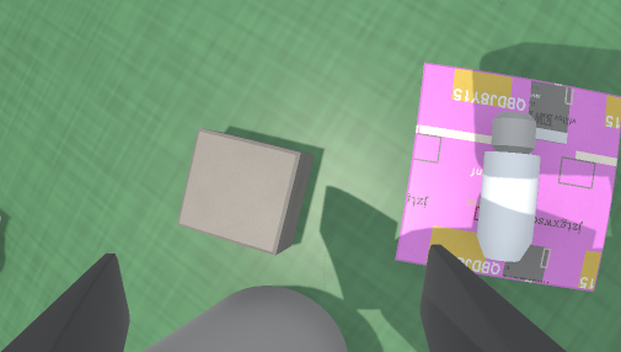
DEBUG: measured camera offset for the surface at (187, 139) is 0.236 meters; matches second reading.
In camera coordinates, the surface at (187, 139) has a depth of 0.236 meters.
